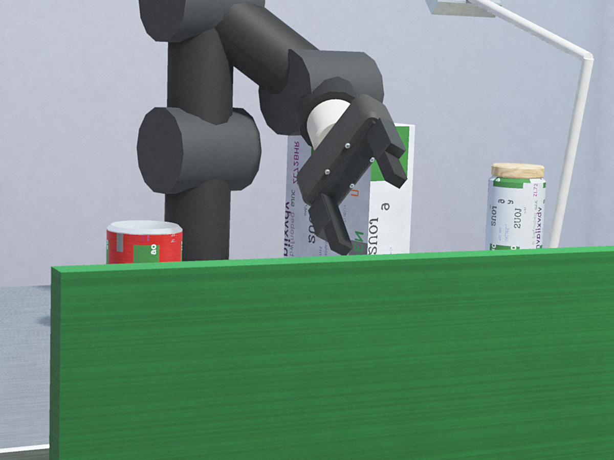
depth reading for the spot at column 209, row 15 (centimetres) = 139
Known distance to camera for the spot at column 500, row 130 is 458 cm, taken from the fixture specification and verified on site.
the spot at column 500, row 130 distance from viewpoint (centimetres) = 458
